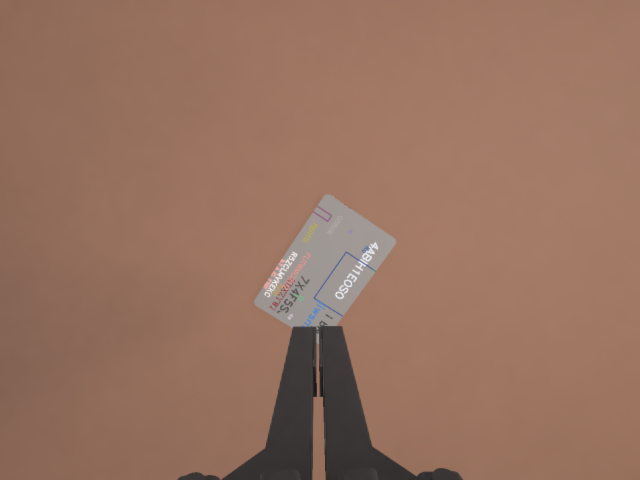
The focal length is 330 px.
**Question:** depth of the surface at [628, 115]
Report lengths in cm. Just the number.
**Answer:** 19

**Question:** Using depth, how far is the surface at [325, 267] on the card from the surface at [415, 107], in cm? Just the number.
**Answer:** 10.9

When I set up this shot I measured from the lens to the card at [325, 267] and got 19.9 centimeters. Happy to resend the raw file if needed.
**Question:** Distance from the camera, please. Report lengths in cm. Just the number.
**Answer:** 19.9

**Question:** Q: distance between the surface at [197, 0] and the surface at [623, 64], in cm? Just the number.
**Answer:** 23.1

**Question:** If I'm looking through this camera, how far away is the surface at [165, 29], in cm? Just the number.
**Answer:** 17.5

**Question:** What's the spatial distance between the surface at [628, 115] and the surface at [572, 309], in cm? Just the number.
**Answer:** 11.6

